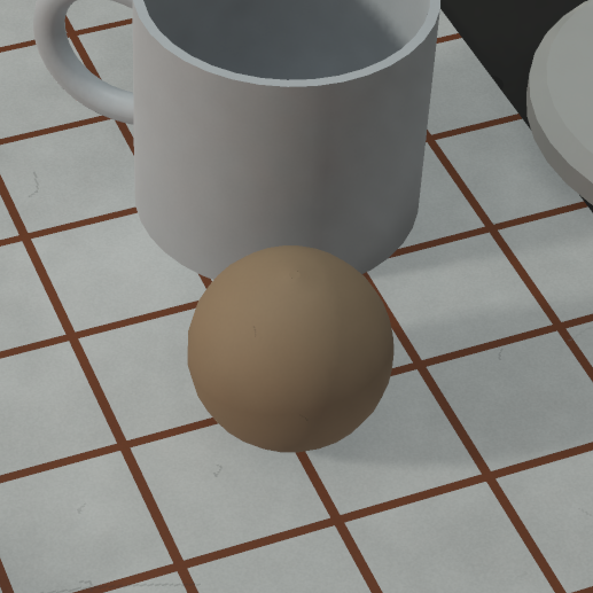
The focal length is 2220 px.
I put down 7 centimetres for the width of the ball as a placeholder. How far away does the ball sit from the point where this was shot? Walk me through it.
Physical size ≈ 5.5 cm
Endpoints: (188, 349), (393, 349)
Apparent size = 393 − 188 = 205 px
Depth = focal length × physical size / apparent size = 2220 × 5.5 / 205 = 59.6 cm
